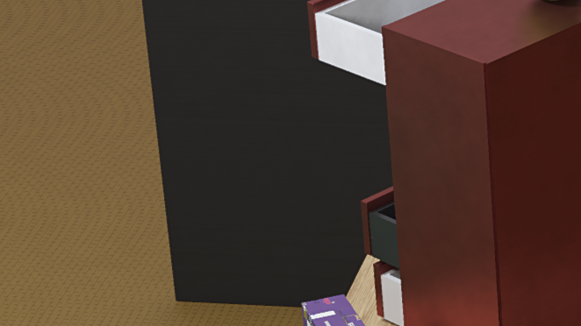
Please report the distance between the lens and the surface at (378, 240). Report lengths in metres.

4.1

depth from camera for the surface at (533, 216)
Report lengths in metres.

3.92

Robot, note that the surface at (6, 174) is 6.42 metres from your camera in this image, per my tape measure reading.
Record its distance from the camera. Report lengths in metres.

6.42

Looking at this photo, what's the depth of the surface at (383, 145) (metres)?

5.58

